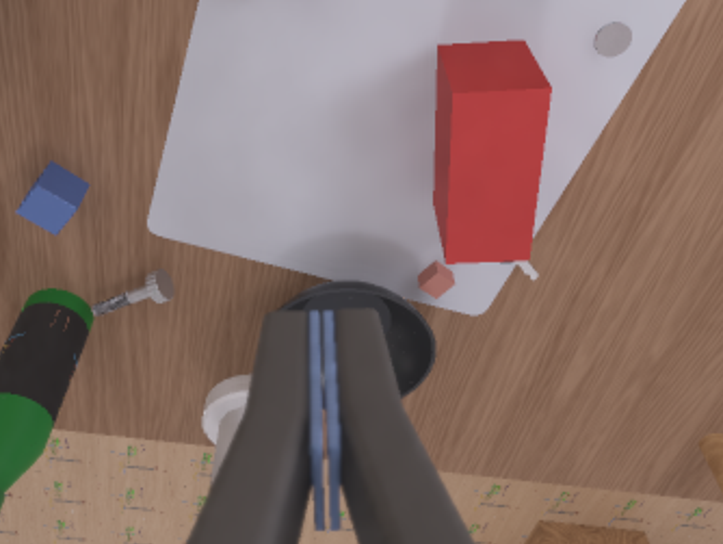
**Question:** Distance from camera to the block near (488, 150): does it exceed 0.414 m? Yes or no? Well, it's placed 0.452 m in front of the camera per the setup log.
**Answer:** yes

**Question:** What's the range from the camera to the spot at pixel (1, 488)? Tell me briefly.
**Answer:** That's 0.505 m.

